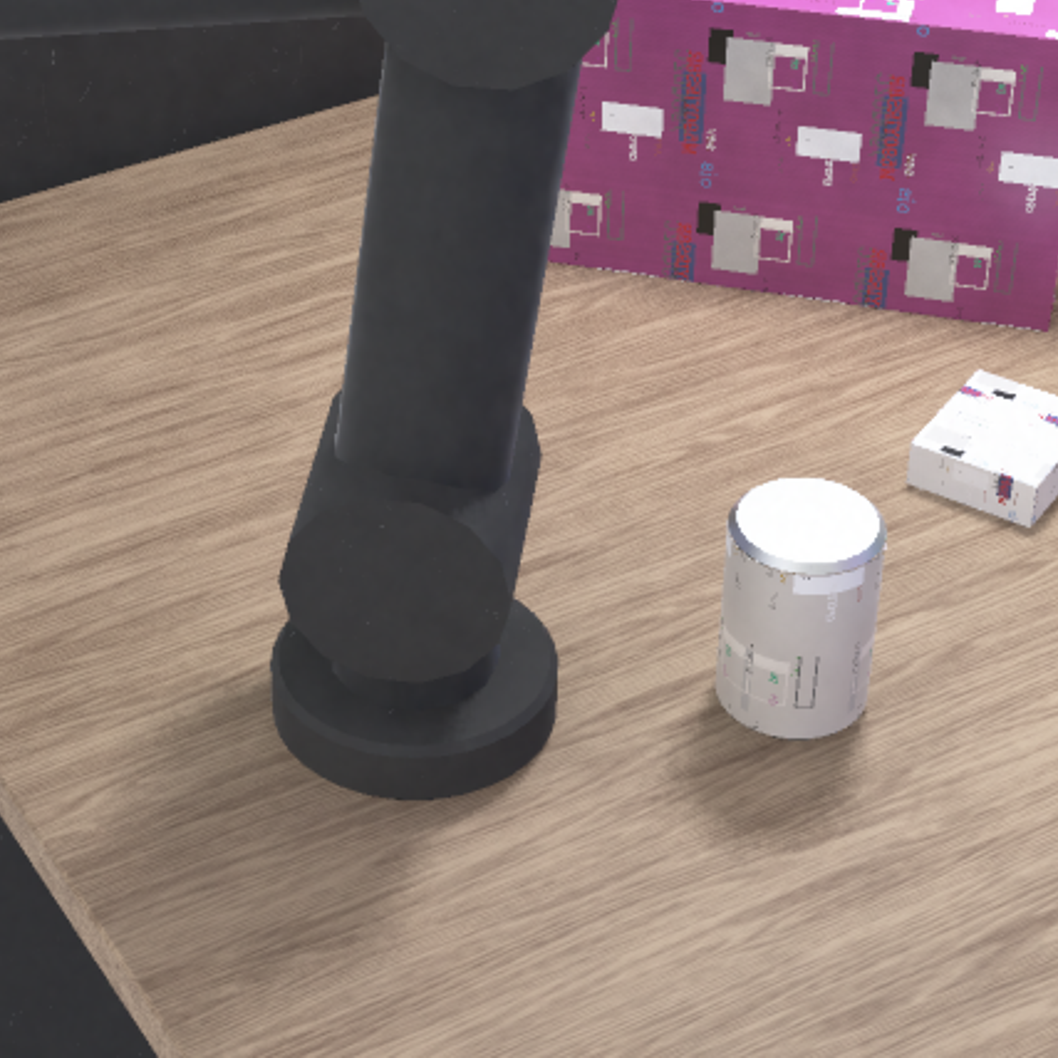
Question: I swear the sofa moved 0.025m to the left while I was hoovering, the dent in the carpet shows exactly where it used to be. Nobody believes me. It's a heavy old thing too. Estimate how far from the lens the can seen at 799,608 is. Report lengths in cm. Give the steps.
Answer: Physical size ≈ 12.7 cm
Opposite edges: (790, 740), (811, 478)
Size in the image = √((811 − 790)² + (740 − 478)²) = 263 px
Focal length ≈ 2870 px
Distance = focal length × physical size ÷ size in the image = 2870 × 12.7 ÷ 263 = 138.6 cm
